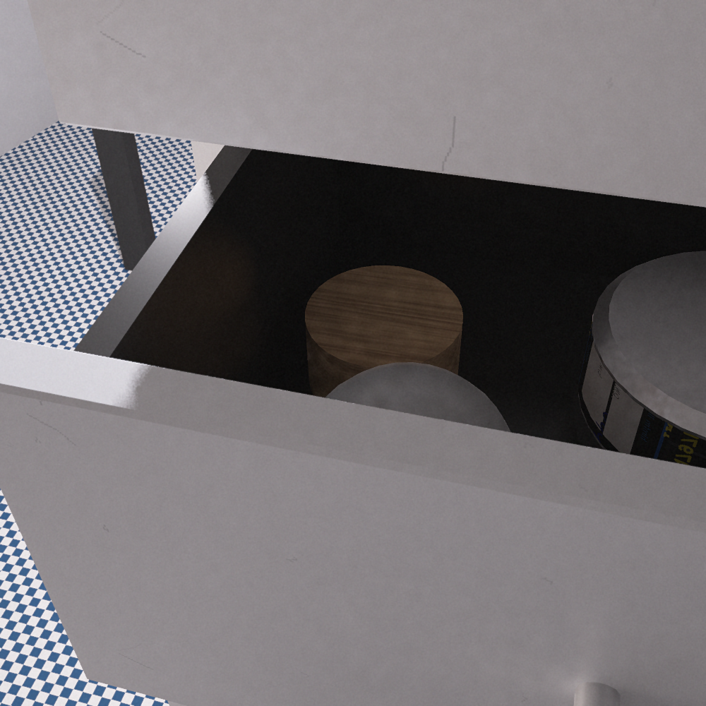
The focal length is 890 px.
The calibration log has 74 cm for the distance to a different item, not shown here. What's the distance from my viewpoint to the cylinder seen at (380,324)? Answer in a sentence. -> The z-distance from the camera to the cylinder seen at (380,324) is 27 cm.
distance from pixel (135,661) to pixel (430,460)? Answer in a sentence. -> From pixel (135,661) to pixel (430,460) it is 11 cm.
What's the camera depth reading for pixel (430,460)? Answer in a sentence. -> The camera is separated from pixel (430,460) by 13 cm.
